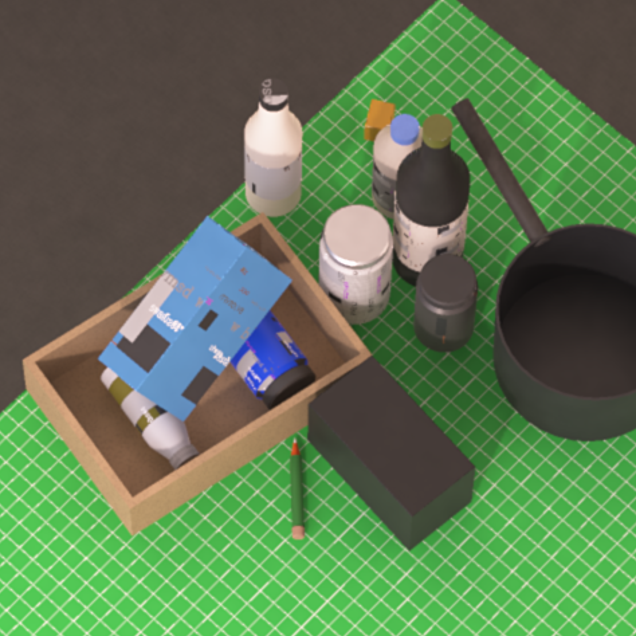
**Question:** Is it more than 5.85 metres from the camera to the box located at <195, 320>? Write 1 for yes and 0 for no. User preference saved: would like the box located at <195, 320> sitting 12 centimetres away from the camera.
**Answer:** 0

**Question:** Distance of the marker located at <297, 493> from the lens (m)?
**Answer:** 4.34 metres

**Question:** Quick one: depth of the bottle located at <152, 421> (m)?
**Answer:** 4.33 metres

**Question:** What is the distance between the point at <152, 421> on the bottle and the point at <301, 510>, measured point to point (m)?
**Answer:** 0.18 metres

